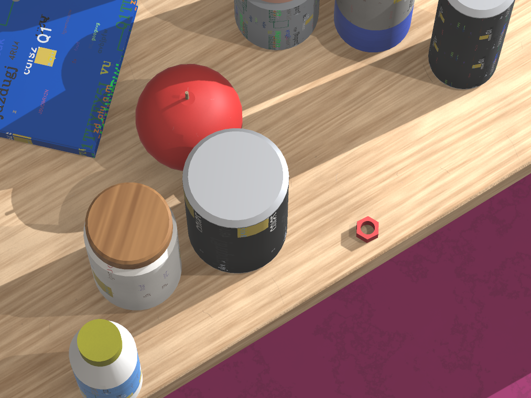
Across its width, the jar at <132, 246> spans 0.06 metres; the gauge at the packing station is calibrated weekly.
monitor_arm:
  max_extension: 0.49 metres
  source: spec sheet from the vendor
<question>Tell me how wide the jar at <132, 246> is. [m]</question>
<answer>0.06 metres.</answer>
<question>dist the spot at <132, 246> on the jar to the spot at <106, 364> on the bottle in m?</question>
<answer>Approx. 0.08 metres.</answer>
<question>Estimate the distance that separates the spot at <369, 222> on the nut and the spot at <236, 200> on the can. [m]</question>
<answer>Approx. 0.14 metres.</answer>
